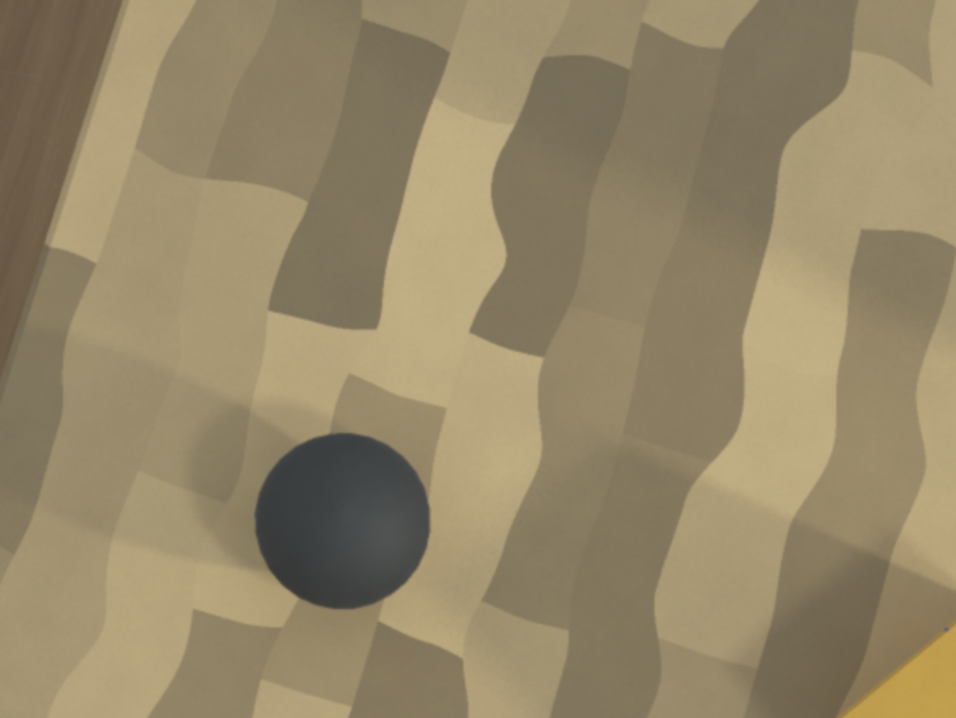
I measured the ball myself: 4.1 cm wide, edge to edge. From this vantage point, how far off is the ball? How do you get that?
True size ≈ 4.1 cm (your figure)
Edges: (255, 521), (430, 521)
Size in the image = 430 - 255 = 175 px
Focal length ≈ 3560 px
Depth = focal length * true size / size in the image = 3560 * 4.1 / 175 = 83.4 cm
